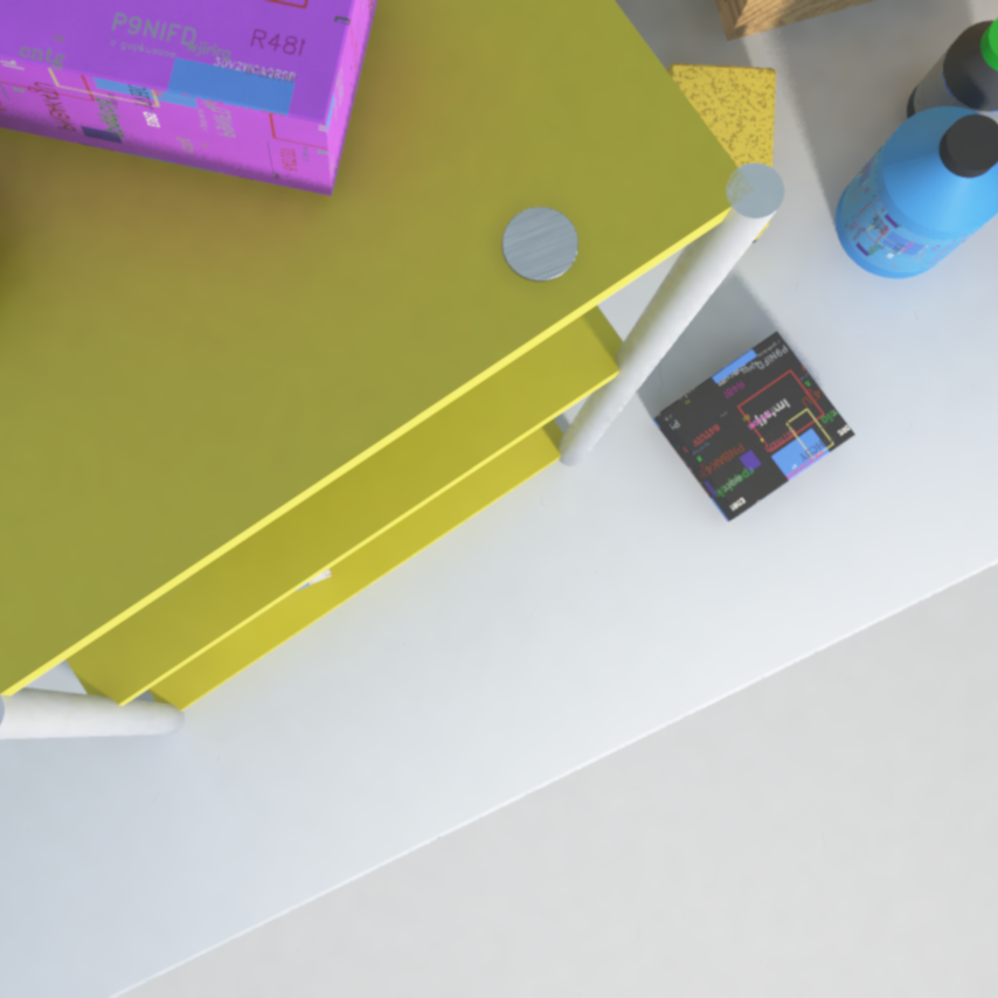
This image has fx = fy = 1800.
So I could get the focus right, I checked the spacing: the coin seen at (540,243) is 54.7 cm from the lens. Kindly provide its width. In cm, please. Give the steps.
Distance = 54.7 cm (your figure)
Edge pixels: (501, 244), (577, 244)
Size in pixels = 577 - 501 = 76 px
Actual size = distance * size in pixels / focal length = 54.7 * 76 / 1800 = 2.3 cm
